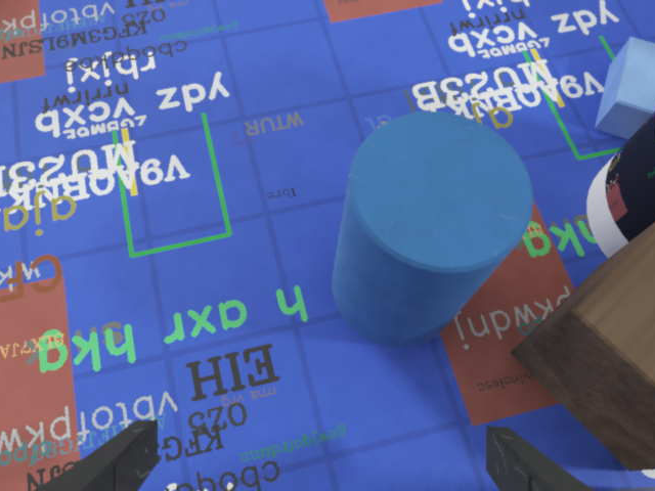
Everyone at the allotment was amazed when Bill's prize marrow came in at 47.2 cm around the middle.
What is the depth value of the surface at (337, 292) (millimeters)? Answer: Its depth is about 201 millimetres.
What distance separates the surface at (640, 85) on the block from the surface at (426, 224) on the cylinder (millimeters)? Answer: That's roughly 146 millimetres.
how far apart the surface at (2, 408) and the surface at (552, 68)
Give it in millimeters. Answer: Around 255 millimetres.
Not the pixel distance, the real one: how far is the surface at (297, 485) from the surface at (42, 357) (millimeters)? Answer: I'd say 97 millimetres.
